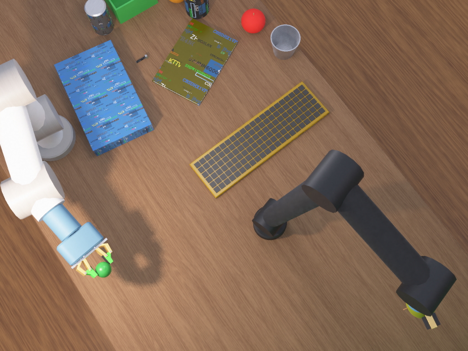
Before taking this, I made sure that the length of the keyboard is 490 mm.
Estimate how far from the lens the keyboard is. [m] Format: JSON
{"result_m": 1.97}
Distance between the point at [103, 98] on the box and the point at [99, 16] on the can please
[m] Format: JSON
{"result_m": 0.28}
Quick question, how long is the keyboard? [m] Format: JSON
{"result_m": 0.49}
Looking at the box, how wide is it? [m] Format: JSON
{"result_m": 0.21}
